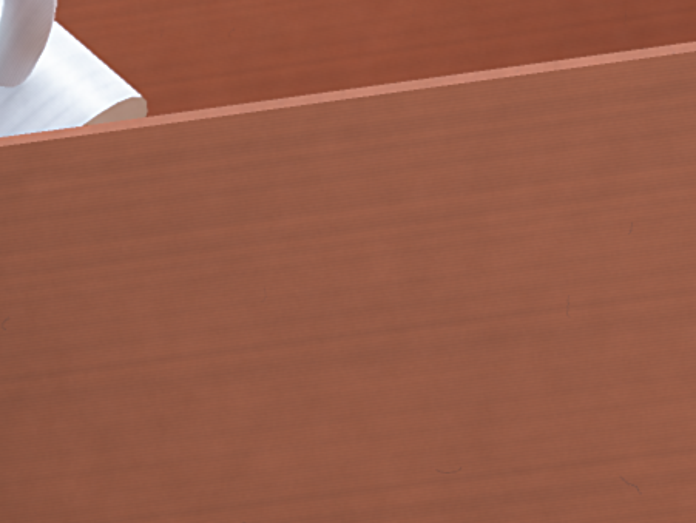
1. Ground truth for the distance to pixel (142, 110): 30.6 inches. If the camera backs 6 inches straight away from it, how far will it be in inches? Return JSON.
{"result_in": 36.6}
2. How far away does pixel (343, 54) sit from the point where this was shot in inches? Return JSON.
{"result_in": 36.1}
